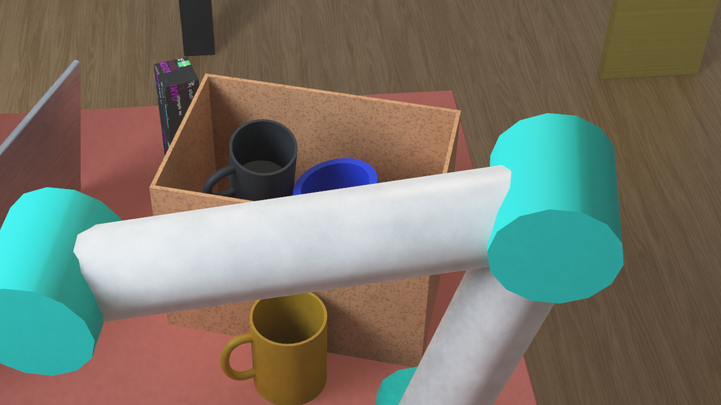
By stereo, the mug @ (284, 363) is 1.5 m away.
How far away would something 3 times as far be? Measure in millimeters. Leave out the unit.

4500

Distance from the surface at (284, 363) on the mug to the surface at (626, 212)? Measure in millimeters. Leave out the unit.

1809

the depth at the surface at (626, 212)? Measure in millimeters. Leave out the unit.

3114

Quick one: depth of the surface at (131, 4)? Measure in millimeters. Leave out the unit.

3751

